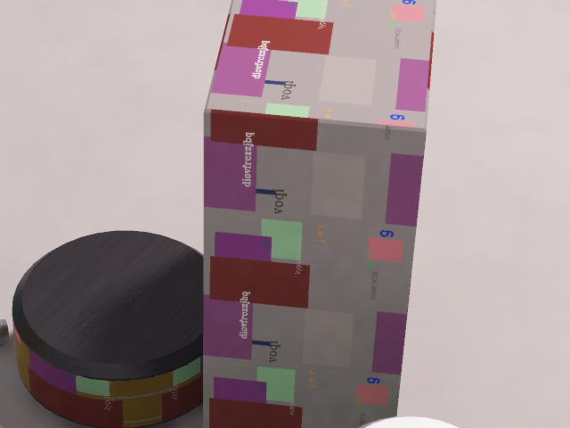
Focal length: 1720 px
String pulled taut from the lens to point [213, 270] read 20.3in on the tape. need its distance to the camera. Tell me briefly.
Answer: 20.3in.
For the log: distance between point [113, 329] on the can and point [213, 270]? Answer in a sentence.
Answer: It comes to 5.7in.
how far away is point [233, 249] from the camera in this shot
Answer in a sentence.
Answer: The camera is 20.1in from point [233, 249].
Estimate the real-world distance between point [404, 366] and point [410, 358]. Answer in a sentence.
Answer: I get 0.2in.
